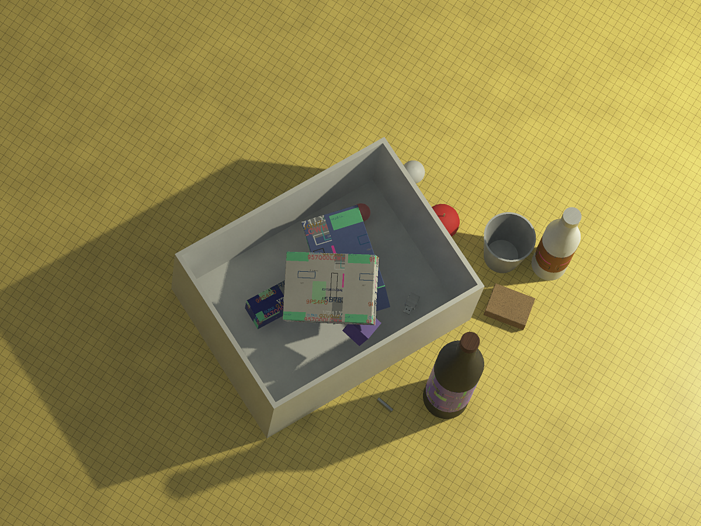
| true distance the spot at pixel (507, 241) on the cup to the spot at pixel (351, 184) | 0.9 ft |
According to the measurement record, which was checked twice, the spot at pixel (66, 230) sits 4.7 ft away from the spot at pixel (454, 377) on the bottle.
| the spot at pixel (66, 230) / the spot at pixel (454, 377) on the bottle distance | 4.7 ft |
